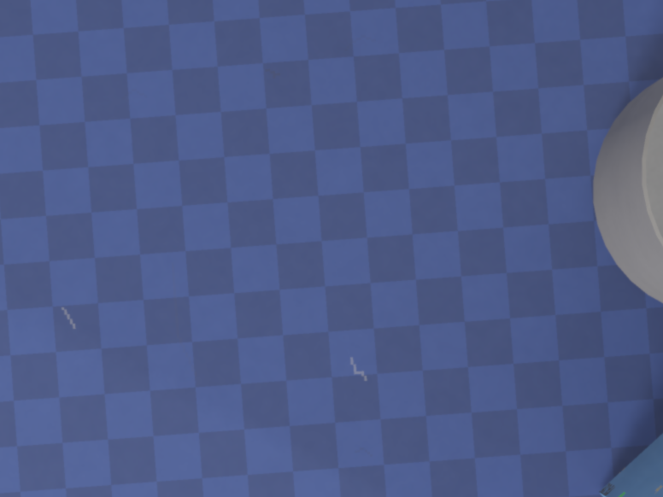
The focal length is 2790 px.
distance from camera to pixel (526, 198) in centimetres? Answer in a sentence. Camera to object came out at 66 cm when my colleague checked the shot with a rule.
Pixel (526, 198) sits 66 cm from the camera.
